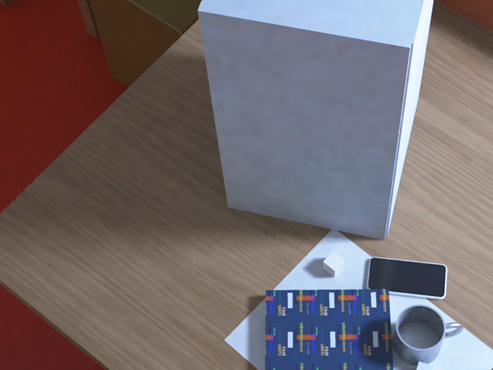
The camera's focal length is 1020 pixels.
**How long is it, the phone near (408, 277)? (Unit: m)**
0.15

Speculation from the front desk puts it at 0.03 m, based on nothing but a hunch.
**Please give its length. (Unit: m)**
0.15

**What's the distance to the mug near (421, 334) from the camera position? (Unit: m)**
1.86

